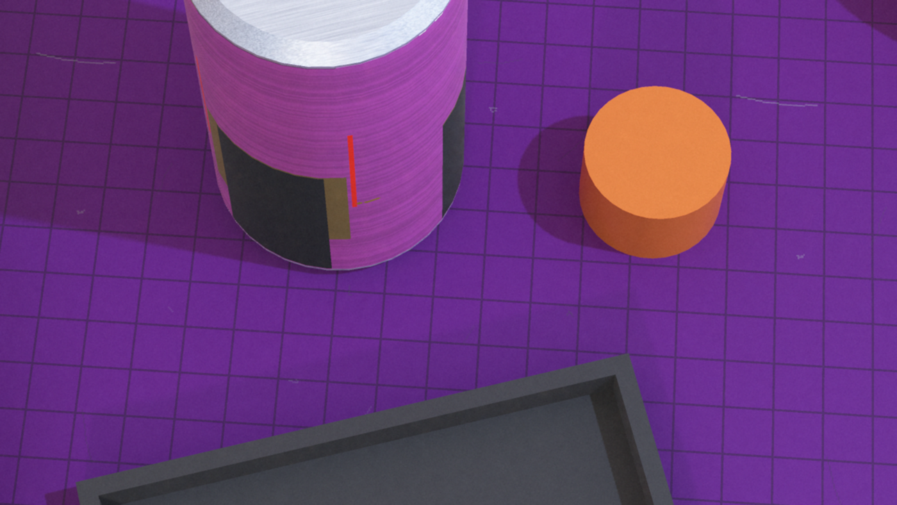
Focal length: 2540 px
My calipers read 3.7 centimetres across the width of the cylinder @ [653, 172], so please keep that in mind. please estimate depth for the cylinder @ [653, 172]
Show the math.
True span ≈ 3.7 cm, as given
Edge pixels: (583, 154), (723, 189)
Span in the image = √((723 - 583)² + (189 - 154)²) = 144 px
Depth = focal length × true span / span in the image = 2540 × 3.7 / 144 = 65.3 cm
